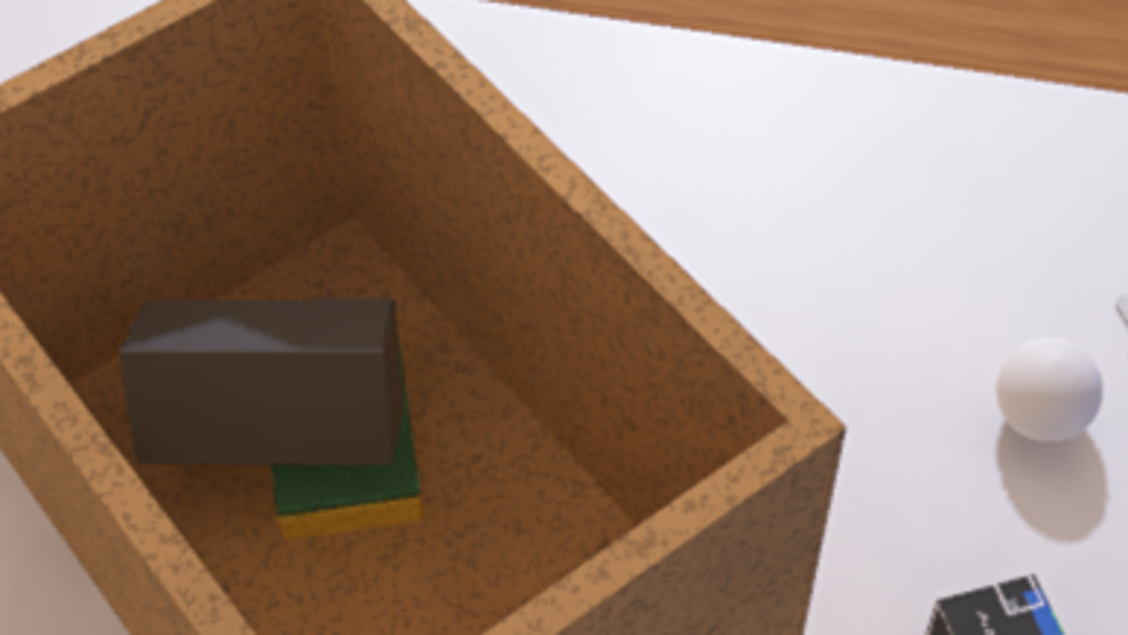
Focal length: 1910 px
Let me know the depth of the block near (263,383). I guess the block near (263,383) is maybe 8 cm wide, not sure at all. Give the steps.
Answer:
Physical size ~ 6.4 cm
Opposite edges: (262, 301), (262, 464)
Size in the image = 464 - 301 = 163 px
Depth = focal length * physical size / size in the image = 1910 * 6.4 / 163 = 75.0 cm
